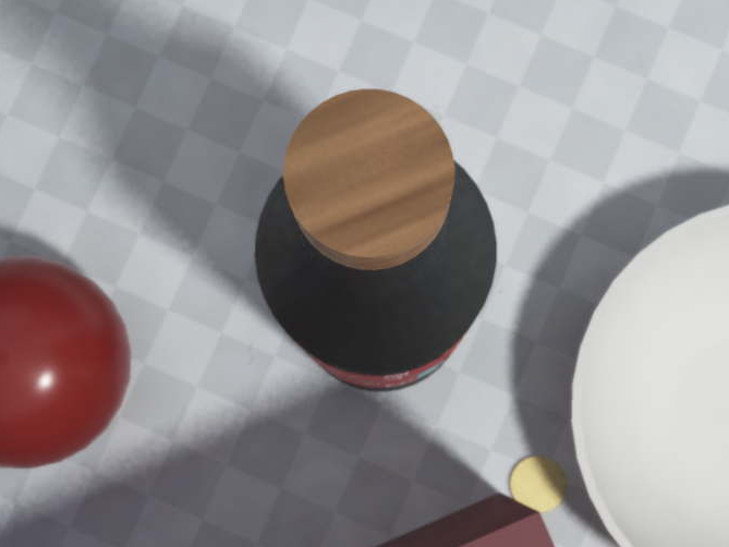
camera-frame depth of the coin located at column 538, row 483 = 44.2 cm.
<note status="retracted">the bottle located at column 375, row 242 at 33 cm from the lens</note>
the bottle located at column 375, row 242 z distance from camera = 22.2 cm.
